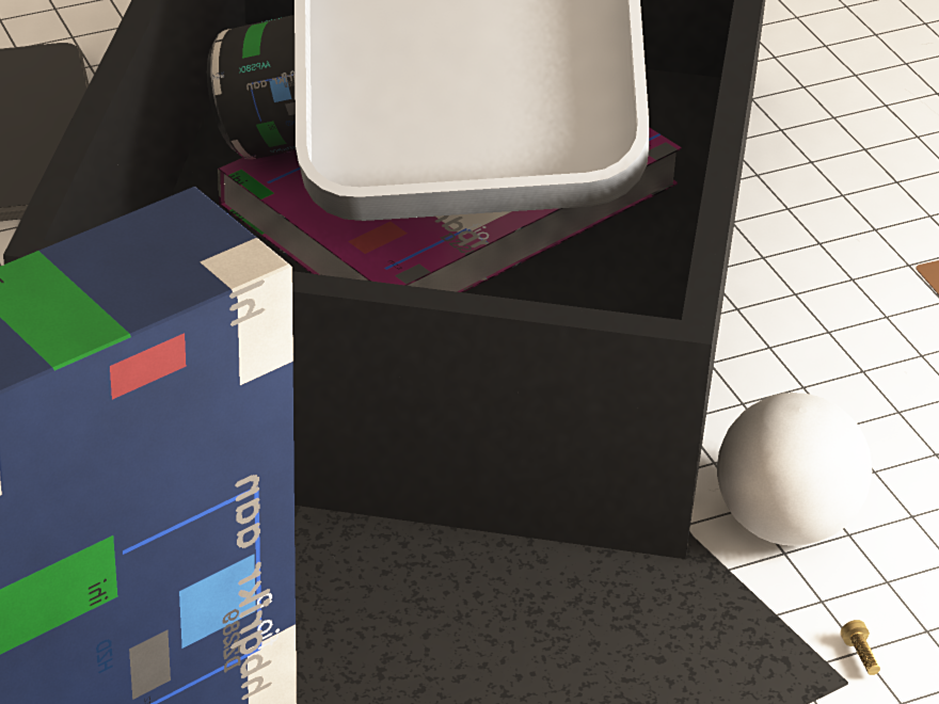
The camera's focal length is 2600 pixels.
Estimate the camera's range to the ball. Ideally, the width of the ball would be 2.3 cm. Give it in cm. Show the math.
Real span ≈ 6.5 cm
Edges: (725, 503), (862, 435)
Span in the image = sqrt((862 - 725)^2 + (503 - 435)^2) = 153 px
Depth = focal length * real span / span in the image = 2600 * 6.5 / 153 = 110.5 cm
